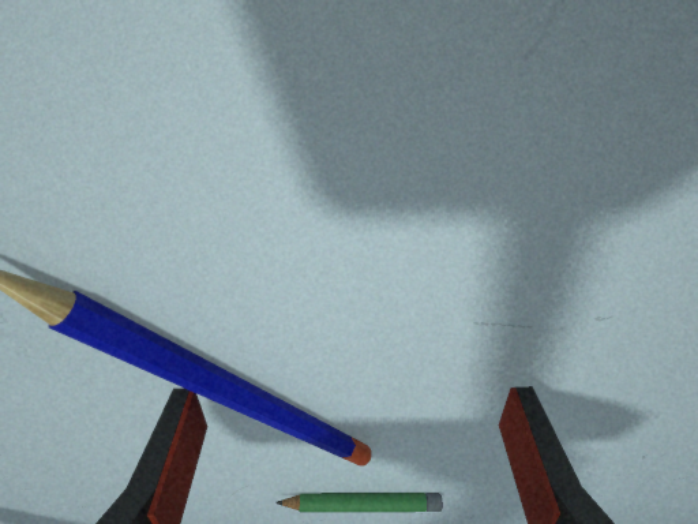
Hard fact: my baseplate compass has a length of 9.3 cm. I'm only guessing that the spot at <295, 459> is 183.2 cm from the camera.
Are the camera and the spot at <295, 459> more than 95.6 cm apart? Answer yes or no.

No.

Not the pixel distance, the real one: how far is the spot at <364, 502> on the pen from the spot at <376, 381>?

Around 15.5 cm.

